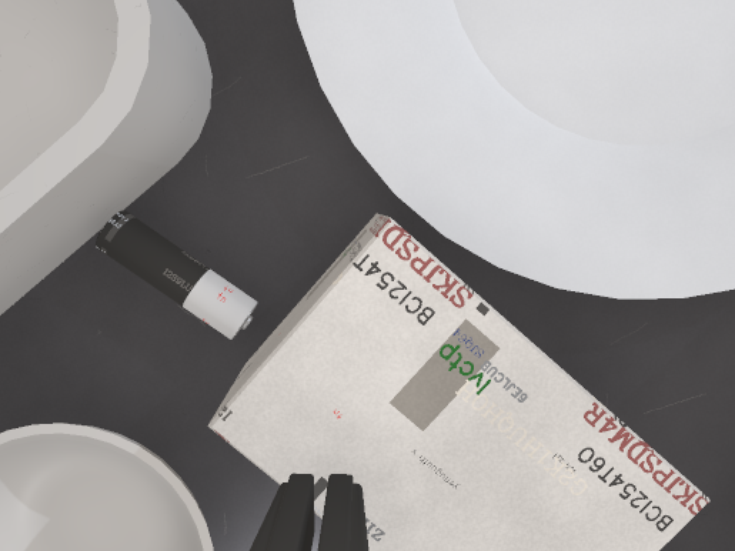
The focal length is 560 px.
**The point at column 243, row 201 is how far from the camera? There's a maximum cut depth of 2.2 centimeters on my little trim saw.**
18 centimeters

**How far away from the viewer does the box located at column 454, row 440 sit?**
13 centimeters

